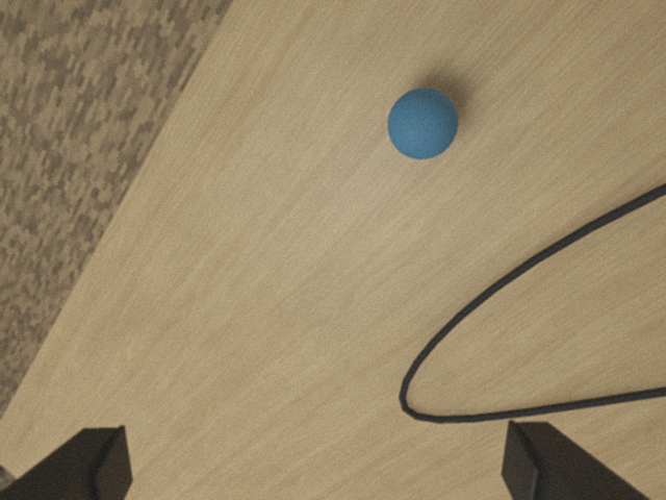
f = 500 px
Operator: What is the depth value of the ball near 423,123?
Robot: Approx. 28.4 cm.
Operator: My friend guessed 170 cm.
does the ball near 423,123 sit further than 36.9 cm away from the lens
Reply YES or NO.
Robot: NO.
